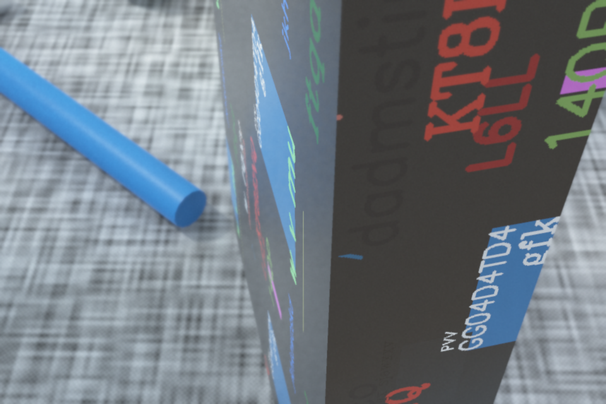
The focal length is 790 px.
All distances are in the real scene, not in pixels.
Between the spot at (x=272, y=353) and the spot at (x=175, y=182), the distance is 14.4 cm.
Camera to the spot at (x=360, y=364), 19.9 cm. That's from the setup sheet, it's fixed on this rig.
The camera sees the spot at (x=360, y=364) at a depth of 19.9 cm.
